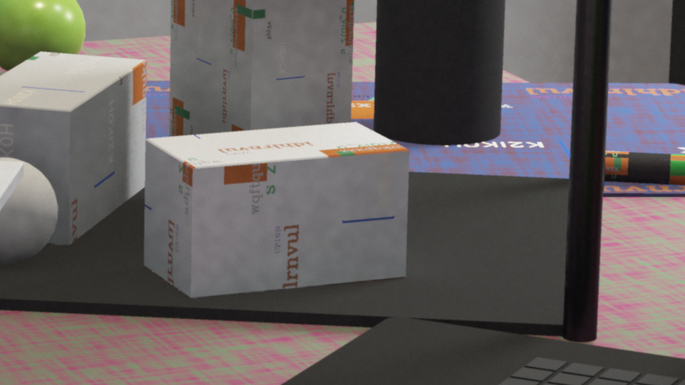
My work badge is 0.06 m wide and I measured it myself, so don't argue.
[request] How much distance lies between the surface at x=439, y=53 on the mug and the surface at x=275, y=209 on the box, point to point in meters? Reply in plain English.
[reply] Just about 0.37 m.
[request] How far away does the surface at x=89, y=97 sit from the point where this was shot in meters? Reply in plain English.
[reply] Roughly 1.98 m.
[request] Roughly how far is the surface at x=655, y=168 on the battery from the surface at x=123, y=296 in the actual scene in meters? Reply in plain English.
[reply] Roughly 0.41 m.
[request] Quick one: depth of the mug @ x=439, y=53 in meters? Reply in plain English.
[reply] Around 2.23 m.
